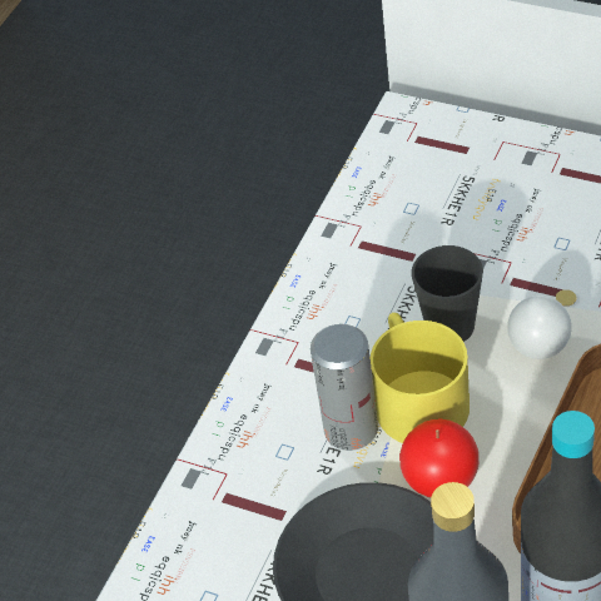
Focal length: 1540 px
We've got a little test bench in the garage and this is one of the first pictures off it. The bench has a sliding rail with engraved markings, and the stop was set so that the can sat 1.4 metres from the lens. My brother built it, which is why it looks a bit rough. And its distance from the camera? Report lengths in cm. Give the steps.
Depth ≈ 140.0 cm (your figure)
Answer: 140.0 cm
